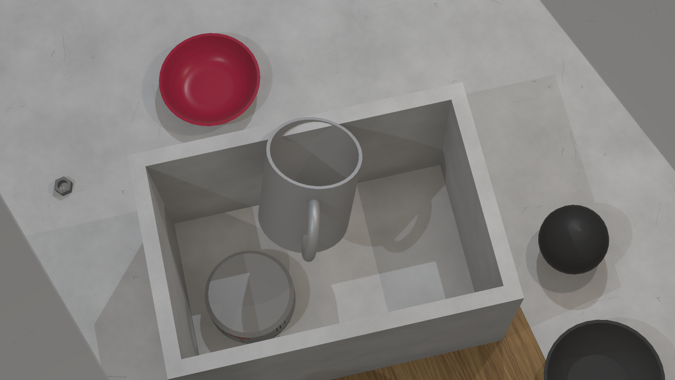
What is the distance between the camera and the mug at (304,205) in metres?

The distance from the camera to the mug at (304,205) is 1.02 m.

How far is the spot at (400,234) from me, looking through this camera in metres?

The spot at (400,234) is at a depth of 1.19 m.

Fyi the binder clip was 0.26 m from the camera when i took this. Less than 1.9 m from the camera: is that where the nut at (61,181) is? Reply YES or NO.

YES

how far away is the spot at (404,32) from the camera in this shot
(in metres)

The camera is separated from the spot at (404,32) by 1.27 m.

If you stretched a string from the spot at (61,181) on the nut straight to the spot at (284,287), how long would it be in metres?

Measured in 3D, the distance from the spot at (61,181) on the nut to the spot at (284,287) is 0.26 m.

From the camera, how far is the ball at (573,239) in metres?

The camera sees the ball at (573,239) at a depth of 1.12 m.

